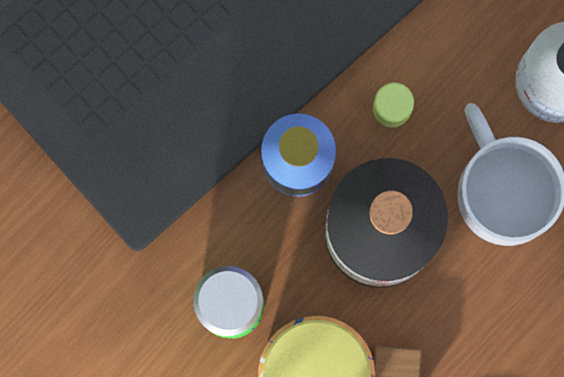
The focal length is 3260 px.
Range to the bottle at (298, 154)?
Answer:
approximately 2.46 m
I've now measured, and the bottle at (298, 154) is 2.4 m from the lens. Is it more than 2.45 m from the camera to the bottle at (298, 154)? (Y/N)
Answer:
N
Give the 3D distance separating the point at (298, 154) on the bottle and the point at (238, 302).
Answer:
approximately 0.12 m
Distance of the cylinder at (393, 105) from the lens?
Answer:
approximately 2.51 m
